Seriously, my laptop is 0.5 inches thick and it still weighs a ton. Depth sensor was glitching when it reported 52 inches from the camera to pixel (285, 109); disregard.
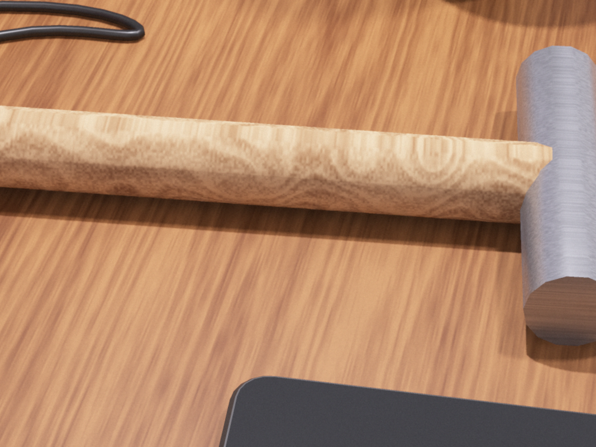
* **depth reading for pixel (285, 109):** 21.5 inches.
